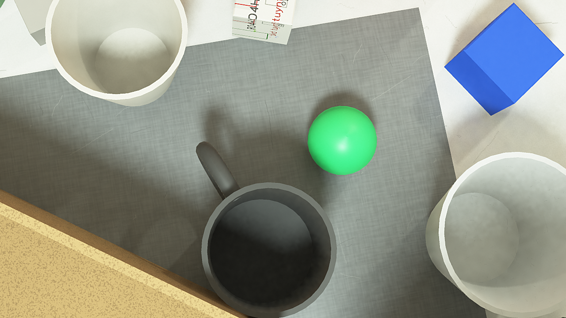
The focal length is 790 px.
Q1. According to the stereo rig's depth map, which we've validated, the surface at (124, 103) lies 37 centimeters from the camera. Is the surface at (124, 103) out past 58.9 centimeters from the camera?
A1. No.

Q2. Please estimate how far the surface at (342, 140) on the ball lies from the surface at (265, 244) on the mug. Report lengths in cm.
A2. 6.7

